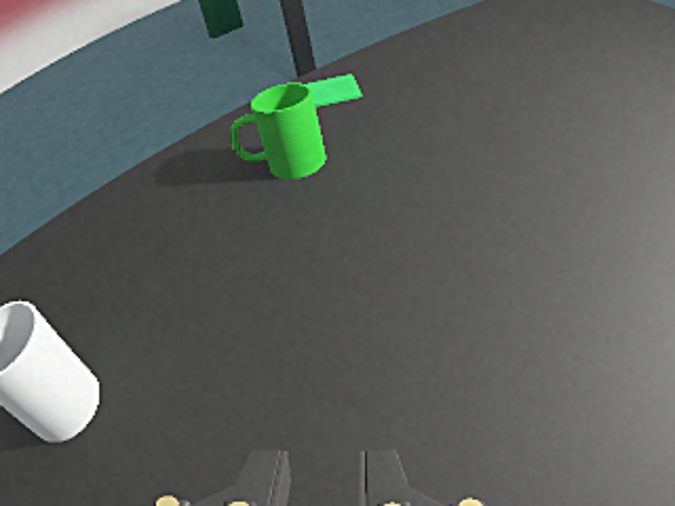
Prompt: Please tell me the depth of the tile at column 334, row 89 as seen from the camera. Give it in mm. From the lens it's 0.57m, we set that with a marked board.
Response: 570 mm

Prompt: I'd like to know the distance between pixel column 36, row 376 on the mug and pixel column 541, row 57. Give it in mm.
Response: 627 mm

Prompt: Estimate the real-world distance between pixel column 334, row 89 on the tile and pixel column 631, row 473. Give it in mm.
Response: 494 mm

